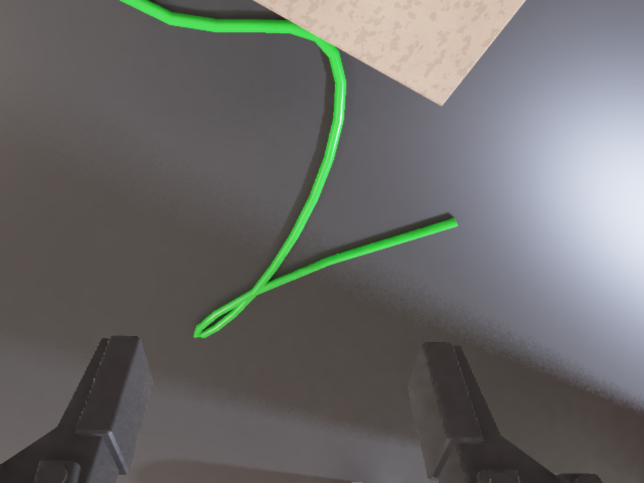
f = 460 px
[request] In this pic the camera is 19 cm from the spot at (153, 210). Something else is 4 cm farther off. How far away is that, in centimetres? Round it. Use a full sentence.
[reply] That would be 23 cm.
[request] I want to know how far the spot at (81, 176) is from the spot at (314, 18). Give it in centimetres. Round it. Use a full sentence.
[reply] Measured point to point, the spot at (81, 176) and the spot at (314, 18) are 11 cm apart.
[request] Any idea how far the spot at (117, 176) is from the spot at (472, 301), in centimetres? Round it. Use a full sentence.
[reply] From the spot at (117, 176) to the spot at (472, 301) it is 18 cm.
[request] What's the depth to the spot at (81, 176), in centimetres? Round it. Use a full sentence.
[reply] The range from the camera to the spot at (81, 176) is 18 cm.
